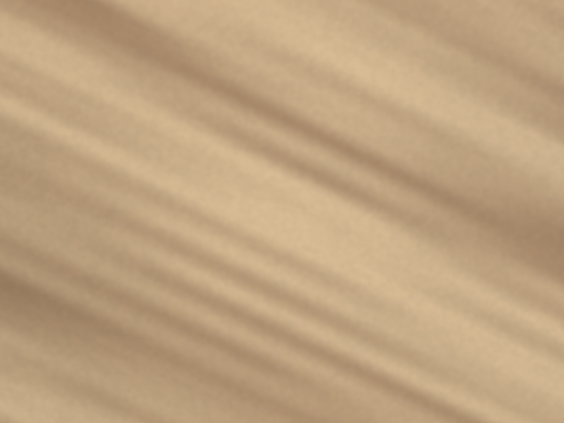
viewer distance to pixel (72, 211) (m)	0.14
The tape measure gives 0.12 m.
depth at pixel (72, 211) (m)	0.12
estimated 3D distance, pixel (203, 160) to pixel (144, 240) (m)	0.01
